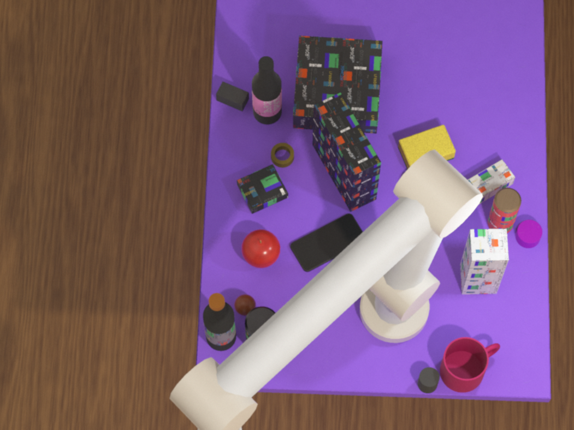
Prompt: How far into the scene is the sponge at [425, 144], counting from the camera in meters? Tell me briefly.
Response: Roughly 3.55 meters from the viewpoint.

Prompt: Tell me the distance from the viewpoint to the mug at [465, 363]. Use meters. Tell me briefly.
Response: Approximately 3.42 meters.

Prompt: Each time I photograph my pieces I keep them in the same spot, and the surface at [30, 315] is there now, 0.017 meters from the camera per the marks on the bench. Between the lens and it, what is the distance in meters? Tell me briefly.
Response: I think there's been a mix-up: it looks like 4.42 meters, not 0.017 meters.

